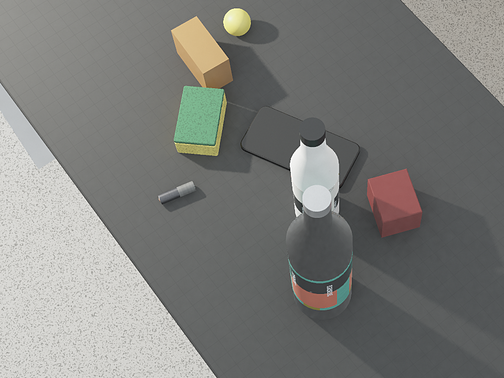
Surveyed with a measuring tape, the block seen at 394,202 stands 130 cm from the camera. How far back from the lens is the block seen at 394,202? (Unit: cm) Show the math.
Depth: about 130.0 cm (your figure)
So the depth is 130.0 cm.
